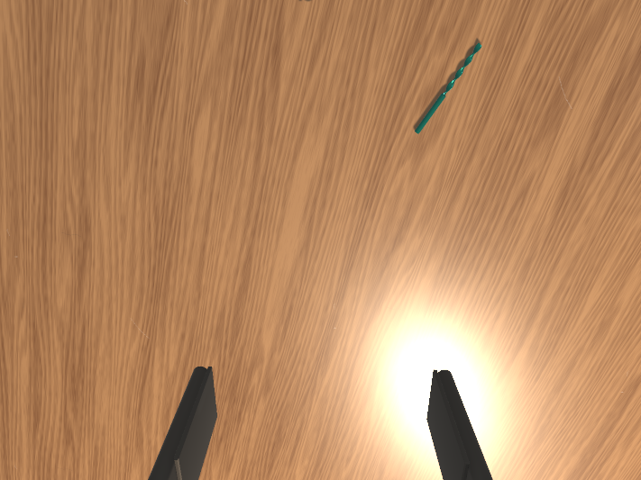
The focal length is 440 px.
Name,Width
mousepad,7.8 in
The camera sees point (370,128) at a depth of 9.9 in.
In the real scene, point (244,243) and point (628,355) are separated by 11 in, point to point.
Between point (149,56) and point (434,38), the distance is 6.1 in.
